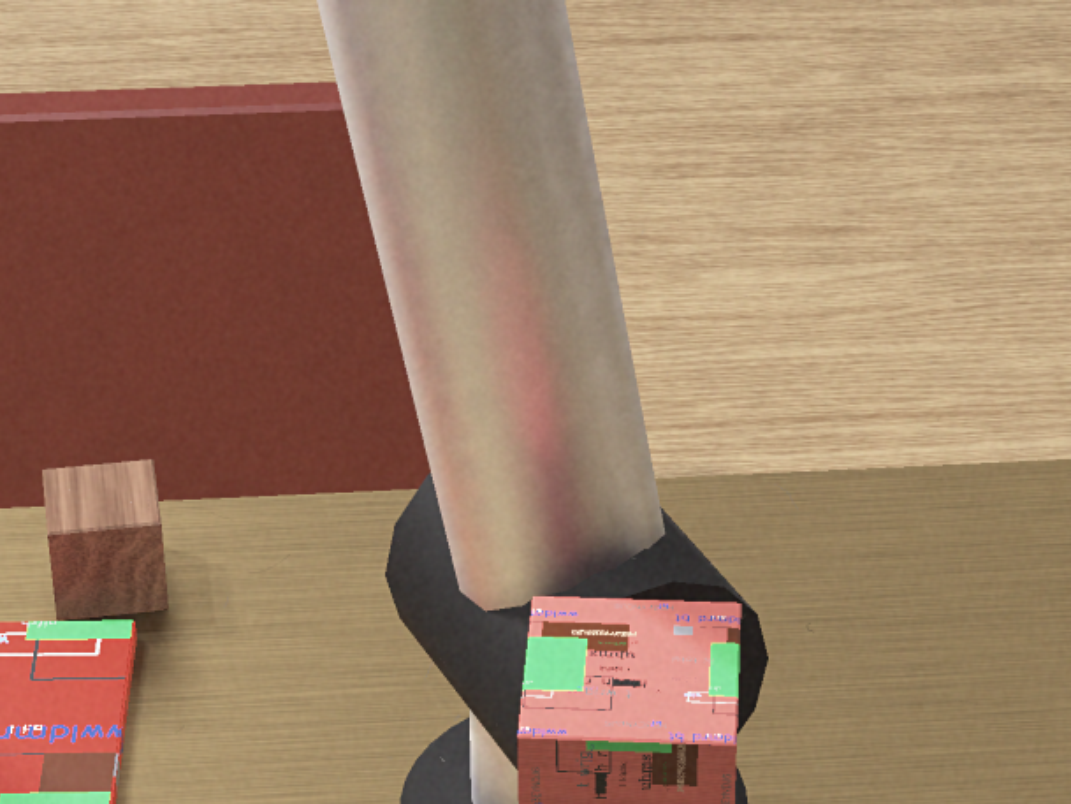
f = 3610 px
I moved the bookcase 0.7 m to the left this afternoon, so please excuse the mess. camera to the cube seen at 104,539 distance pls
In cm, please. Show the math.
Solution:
Real span ≈ 4.5 cm
Opposite edges: (50, 545), (160, 534)
Span in pixels = √((160 − 50)² + (545 − 534)²) = 111 px
Distance from the camera = focal length × real span ÷ span in pixels = 3610 × 4.5 ÷ 111 = 146.4 cm
